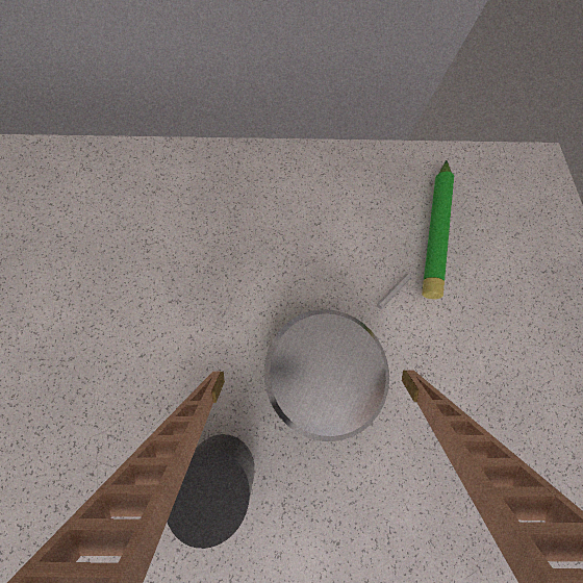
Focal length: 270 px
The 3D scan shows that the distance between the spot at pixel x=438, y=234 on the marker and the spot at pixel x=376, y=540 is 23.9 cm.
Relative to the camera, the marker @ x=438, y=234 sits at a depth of 23.4 cm.
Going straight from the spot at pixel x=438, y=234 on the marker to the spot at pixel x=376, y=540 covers 23.9 cm.
